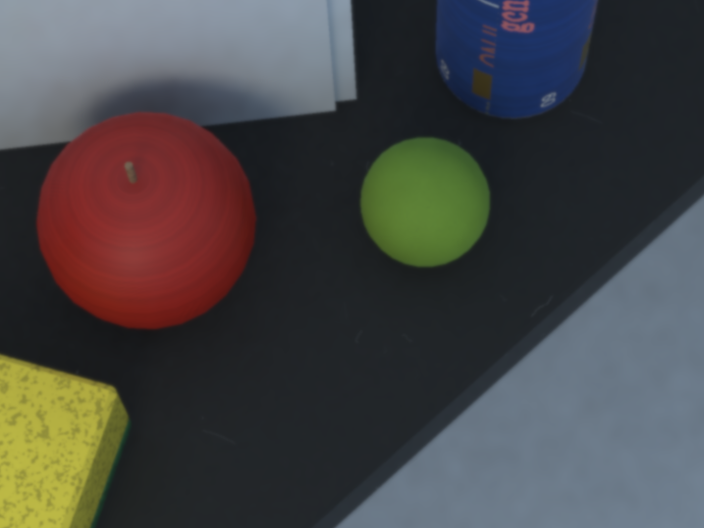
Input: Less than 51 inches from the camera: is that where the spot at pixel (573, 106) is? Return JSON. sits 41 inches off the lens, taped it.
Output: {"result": true}
